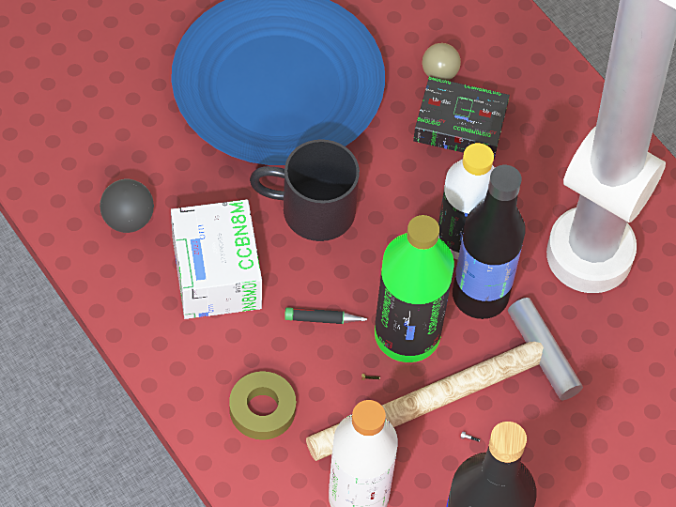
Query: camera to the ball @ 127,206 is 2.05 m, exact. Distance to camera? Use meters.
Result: 2.05 m
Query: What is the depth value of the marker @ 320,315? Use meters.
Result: 2.04 m
